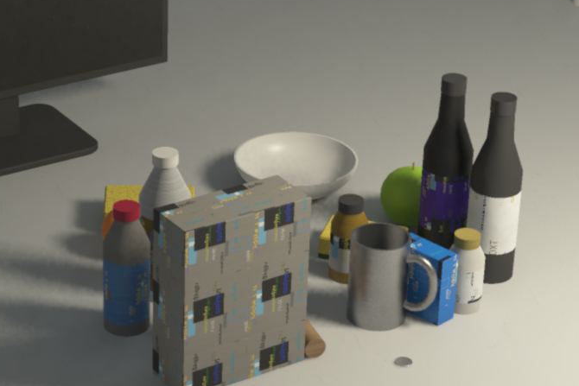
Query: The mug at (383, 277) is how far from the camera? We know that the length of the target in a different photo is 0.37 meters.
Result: approx. 2.23 meters
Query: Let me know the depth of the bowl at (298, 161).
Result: approx. 2.63 meters
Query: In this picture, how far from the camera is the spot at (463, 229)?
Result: approx. 2.29 meters
